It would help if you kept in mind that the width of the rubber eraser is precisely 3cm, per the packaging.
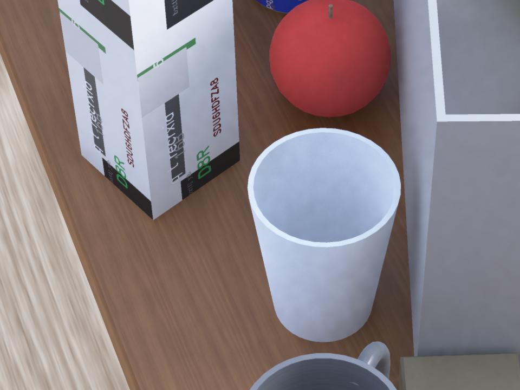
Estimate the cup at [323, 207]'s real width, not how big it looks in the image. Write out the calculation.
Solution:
Distance from the camera ≈ 95.7 cm
Edge pixels: (260, 249), (394, 218)
Apparent span = √((394 - 260)² + (249 - 218)²) = 138 px
Focal length ≈ 1790 px
Physical span = distance from the camera · apparent span / focal length = 95.7 · 138 / 1790 = 7.4 cm
